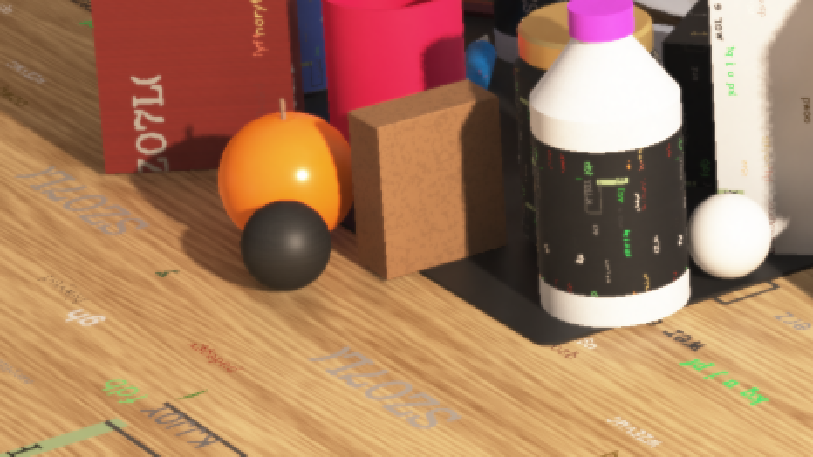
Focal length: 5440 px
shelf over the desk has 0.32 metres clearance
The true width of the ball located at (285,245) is 0.04 metres.
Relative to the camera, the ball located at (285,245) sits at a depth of 2.53 metres.
